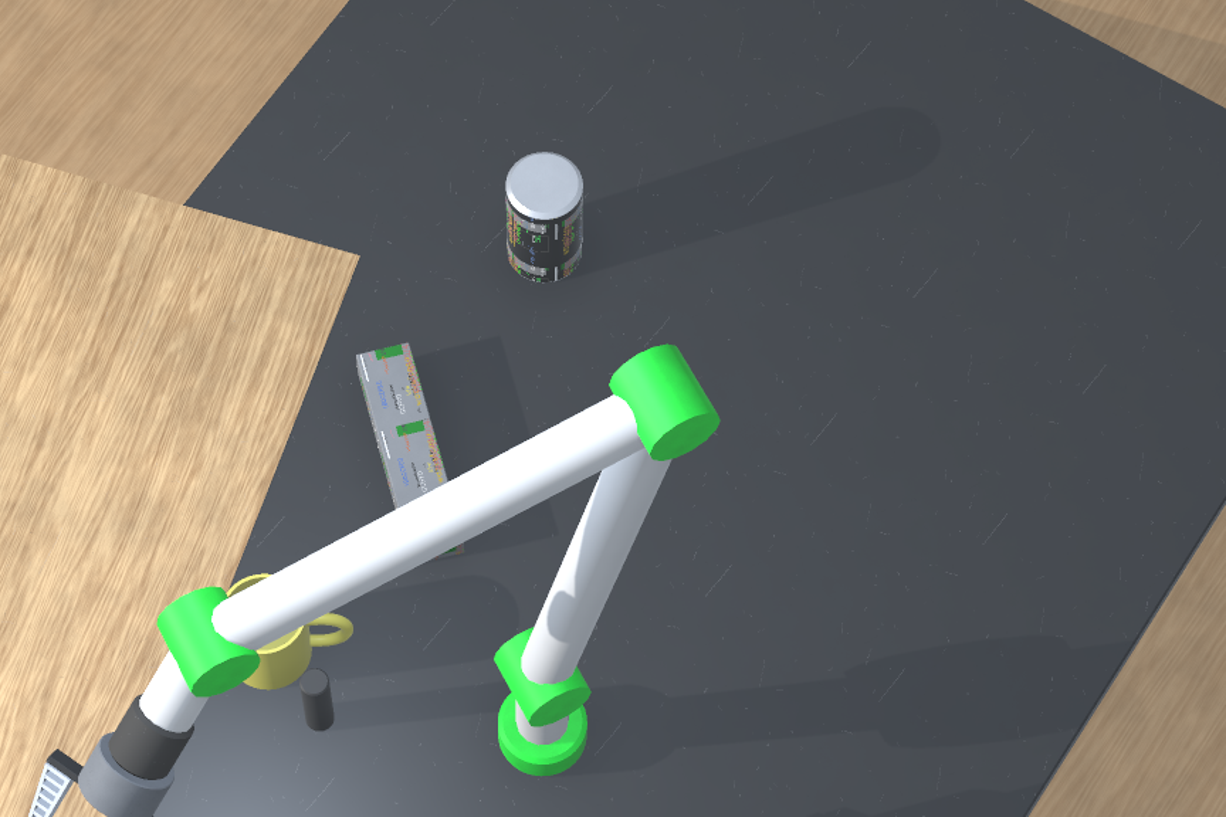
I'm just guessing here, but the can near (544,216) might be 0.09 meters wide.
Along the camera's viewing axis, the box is 3.03 meters out.
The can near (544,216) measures 0.06 meters across.
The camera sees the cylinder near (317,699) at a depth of 2.88 meters.
